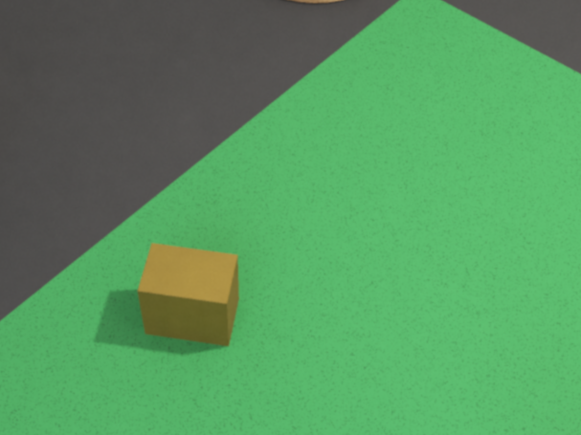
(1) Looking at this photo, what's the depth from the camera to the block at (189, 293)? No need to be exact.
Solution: 55 cm
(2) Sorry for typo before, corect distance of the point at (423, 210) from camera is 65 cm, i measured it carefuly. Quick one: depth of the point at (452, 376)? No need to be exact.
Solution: 57 cm
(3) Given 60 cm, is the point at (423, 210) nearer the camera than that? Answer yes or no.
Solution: no
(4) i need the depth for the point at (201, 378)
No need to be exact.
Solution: 57 cm
